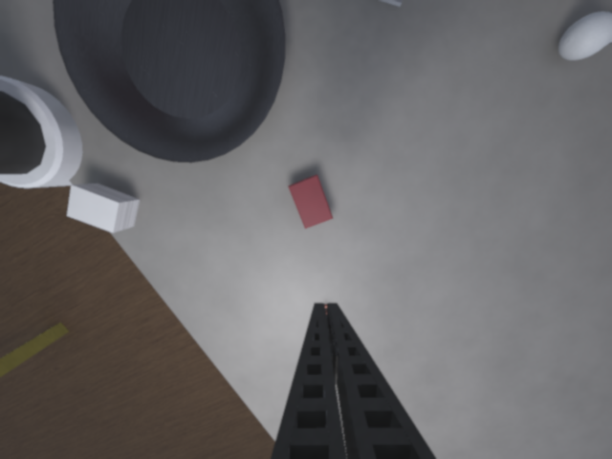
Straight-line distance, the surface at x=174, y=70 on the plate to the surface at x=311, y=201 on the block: 16 cm.
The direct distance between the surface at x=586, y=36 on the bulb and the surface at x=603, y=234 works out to 18.5 cm.
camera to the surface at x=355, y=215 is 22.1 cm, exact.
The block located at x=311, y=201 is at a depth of 20.3 cm.
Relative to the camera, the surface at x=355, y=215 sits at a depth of 22.1 cm.
